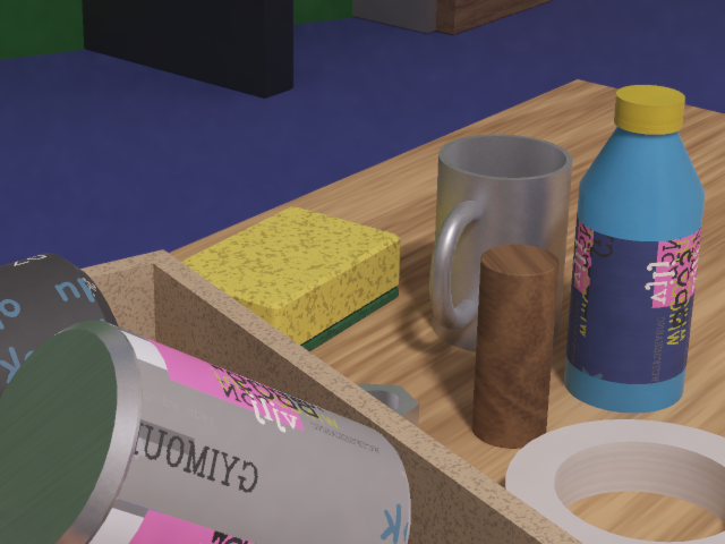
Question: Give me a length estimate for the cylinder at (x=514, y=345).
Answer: 0.089 m.

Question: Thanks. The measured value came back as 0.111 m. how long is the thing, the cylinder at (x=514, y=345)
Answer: 0.111 m.

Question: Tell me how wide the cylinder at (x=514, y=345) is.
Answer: 0.041 m.

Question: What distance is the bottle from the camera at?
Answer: 0.926 m.

